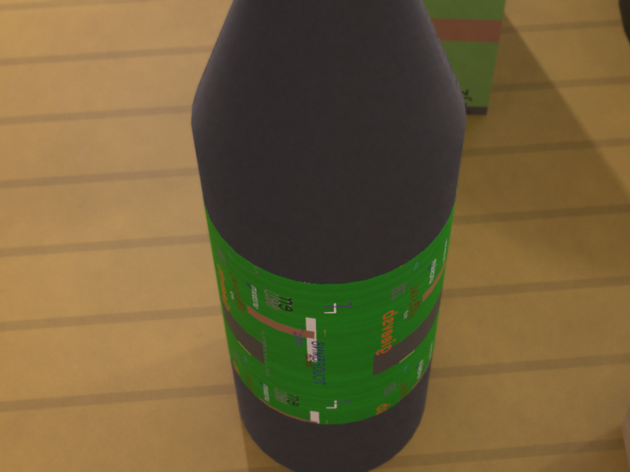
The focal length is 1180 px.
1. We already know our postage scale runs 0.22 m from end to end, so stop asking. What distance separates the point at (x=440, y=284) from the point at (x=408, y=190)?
0.06 m
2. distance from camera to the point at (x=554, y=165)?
0.419 m
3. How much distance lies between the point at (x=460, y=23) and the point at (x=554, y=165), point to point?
0.065 m
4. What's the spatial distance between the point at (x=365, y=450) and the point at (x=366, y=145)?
0.138 m
